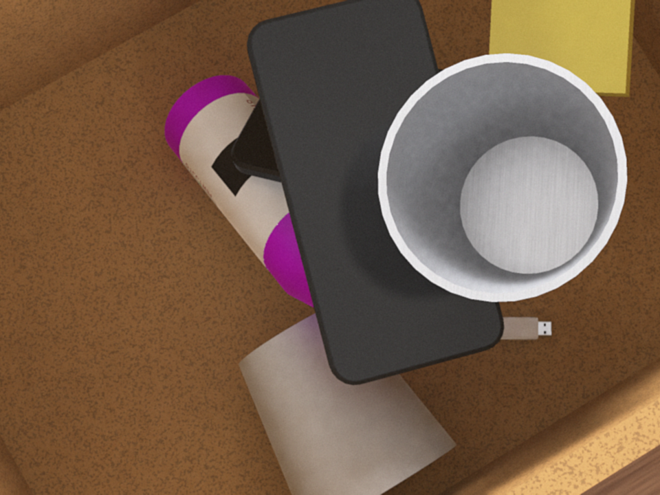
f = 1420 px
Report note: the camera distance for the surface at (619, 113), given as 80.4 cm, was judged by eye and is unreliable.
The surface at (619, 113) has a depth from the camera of 72.2 cm.
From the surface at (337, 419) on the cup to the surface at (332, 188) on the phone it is 10.4 cm.
